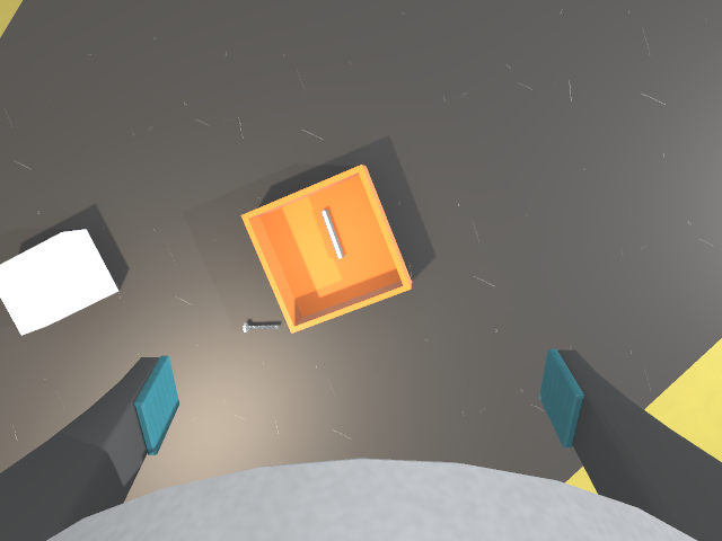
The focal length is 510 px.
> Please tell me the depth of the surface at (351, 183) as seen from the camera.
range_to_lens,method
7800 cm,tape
That 7800 cm doesn't fit this picture. I'd estimate 37.4 cm.
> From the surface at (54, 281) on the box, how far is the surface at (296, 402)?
20.5 cm
